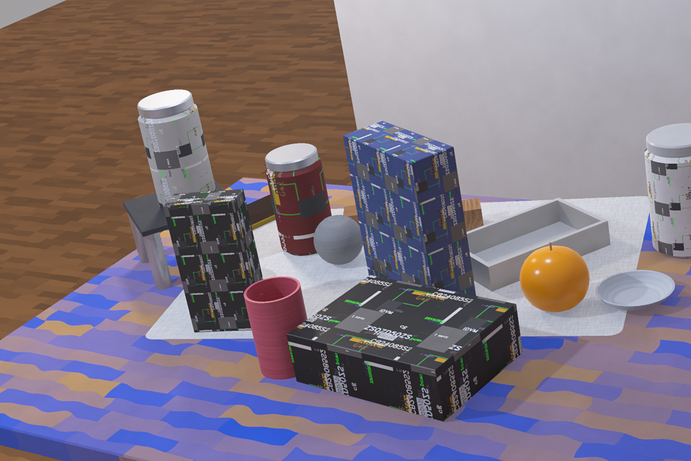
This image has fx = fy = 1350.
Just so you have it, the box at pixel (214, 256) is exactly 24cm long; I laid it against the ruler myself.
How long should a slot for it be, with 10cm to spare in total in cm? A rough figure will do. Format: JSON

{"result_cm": 34}

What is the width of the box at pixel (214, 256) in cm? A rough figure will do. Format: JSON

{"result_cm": 13}

